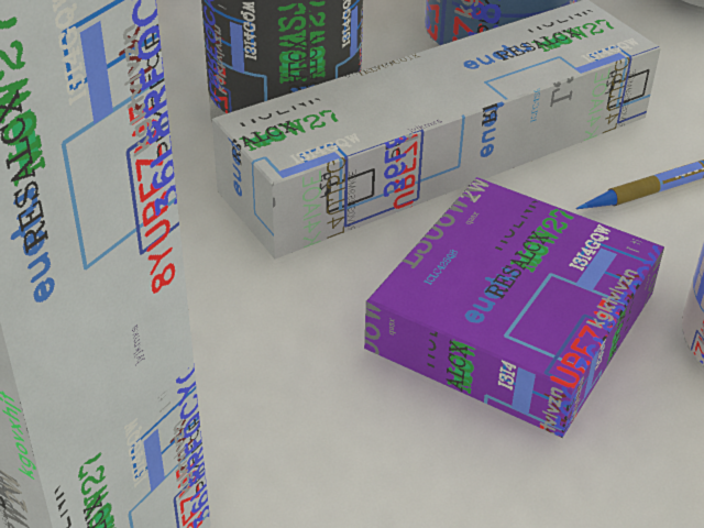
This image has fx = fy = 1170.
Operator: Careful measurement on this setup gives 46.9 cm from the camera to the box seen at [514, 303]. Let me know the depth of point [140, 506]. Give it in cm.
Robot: 37.1
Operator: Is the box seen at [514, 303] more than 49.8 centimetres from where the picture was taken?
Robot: No
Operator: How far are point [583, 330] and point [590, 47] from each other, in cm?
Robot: 18.9
